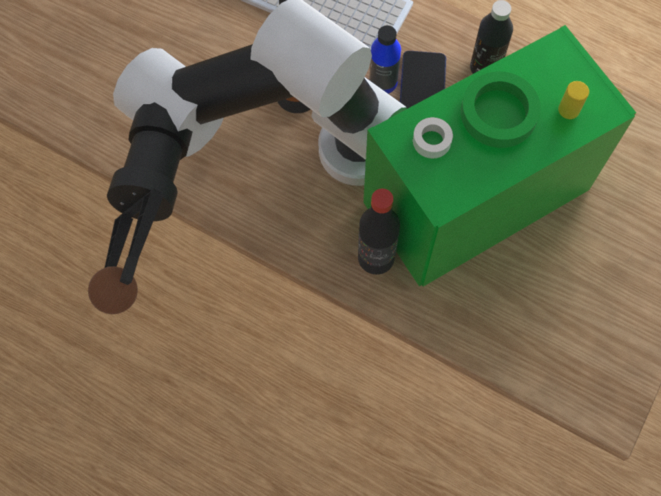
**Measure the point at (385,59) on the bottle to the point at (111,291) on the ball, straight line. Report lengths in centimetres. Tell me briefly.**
approx 64.2 cm

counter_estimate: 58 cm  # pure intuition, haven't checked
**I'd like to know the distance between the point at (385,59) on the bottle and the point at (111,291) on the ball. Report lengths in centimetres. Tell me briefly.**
It comes to 64.2 cm.

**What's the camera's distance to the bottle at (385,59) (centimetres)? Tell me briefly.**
The depth is 143.7 cm.

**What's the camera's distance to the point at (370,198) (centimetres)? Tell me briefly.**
The point at (370,198) sits about 140.3 cm away.

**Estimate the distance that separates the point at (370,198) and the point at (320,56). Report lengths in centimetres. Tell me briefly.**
It's about 40 cm.

